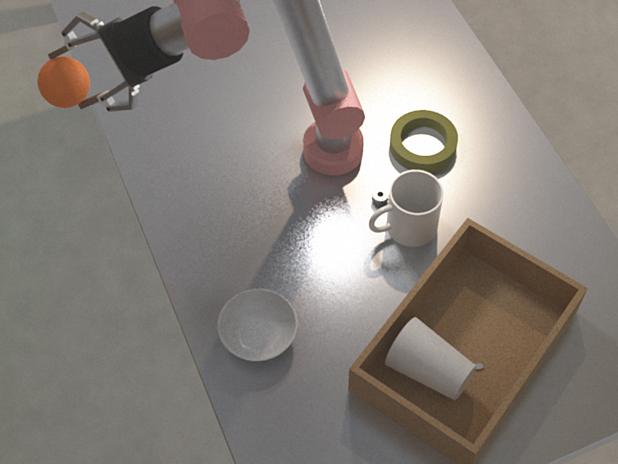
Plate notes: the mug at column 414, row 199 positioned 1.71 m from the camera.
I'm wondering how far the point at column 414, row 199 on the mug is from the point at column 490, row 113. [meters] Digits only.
0.26
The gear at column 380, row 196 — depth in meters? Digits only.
1.73
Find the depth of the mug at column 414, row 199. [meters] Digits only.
1.71
